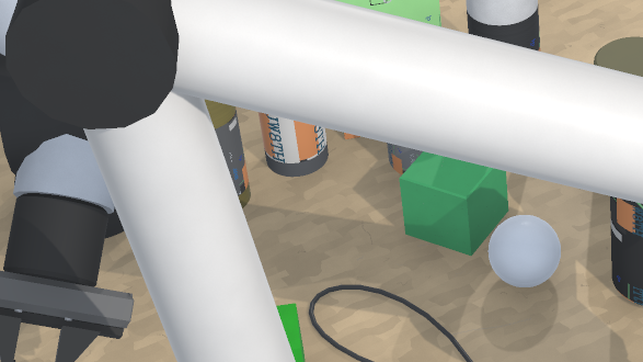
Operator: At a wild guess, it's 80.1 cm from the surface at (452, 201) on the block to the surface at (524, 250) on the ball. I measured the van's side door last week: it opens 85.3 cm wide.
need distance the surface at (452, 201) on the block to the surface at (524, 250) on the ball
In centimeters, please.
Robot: 7.8
